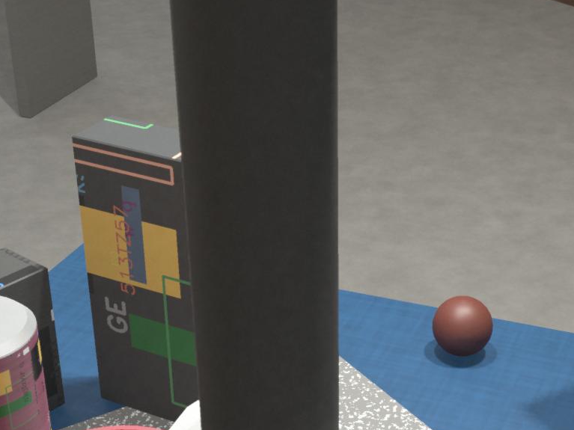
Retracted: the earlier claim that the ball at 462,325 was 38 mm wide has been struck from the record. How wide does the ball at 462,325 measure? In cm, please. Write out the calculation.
Depth ≈ 81.2 cm
Edge pixels: (441, 346), (484, 304)
Span in pixels = √((484 - 441)² + (346 - 304)²) = 60 px
Focal length ≈ 1250 px
Physical span = depth · span in pixels / focal length = 81.2 · 60 / 1250 = 3.9 cm
